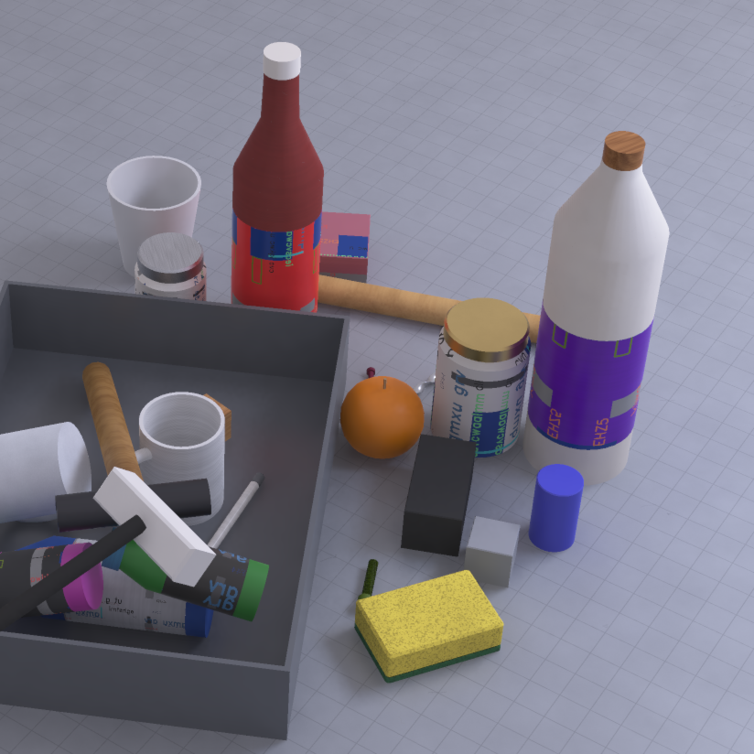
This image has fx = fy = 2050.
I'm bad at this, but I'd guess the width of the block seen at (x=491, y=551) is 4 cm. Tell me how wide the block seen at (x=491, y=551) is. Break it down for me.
Depth ≈ 158.1 cm
Opposite edges: (467, 546), (515, 556)
Size in pixels = √((515 − 467)² + (556 − 546)²) = 49 px
True size = depth × size in pixels ÷ focal length = 158.1 × 49 ÷ 2050 = 3.8 cm
